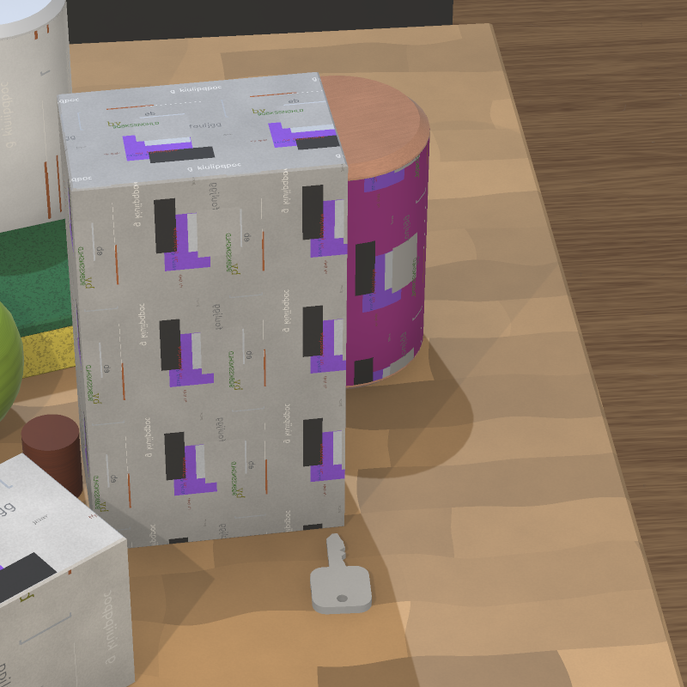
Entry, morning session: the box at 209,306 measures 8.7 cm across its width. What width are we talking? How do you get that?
Real span = 8.7 cm (given)
No estimate is needed, so the answer is 8.7 cm.
